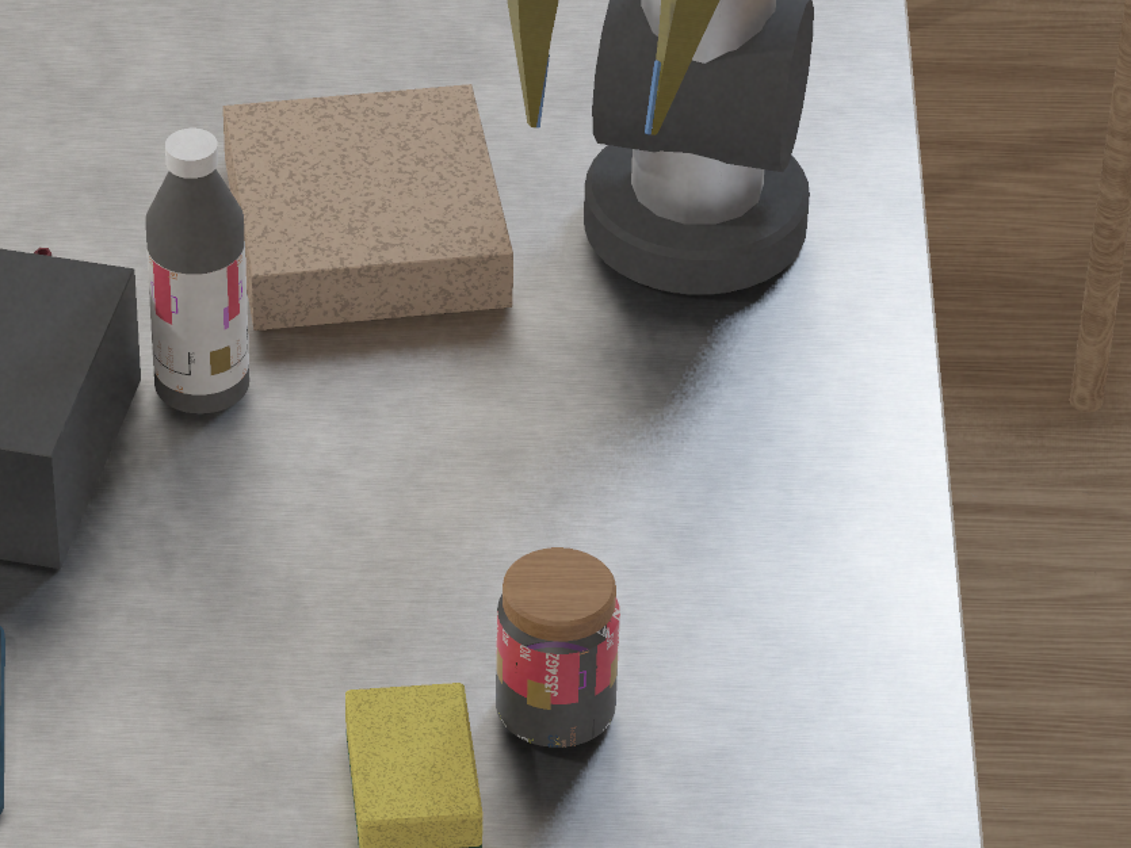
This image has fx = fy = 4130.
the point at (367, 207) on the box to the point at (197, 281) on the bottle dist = 18 centimetres
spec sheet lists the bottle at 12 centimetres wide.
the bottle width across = 12 centimetres
